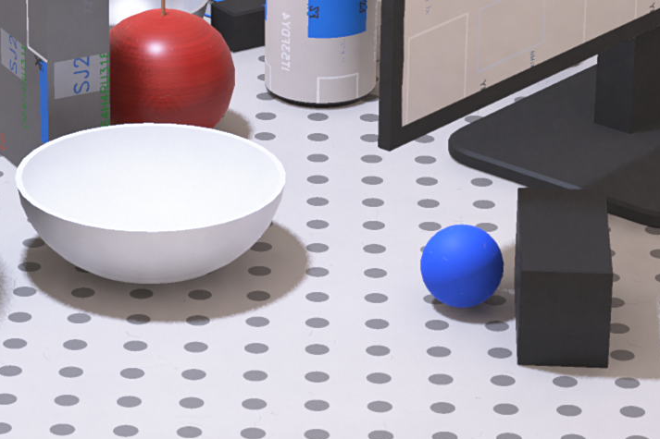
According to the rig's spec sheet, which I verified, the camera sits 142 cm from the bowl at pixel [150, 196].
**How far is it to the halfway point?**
71 cm.

